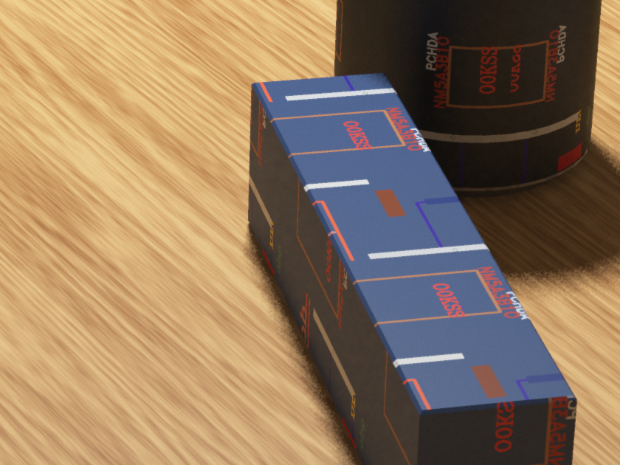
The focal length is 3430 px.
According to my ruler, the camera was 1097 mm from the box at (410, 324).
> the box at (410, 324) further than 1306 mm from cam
No.
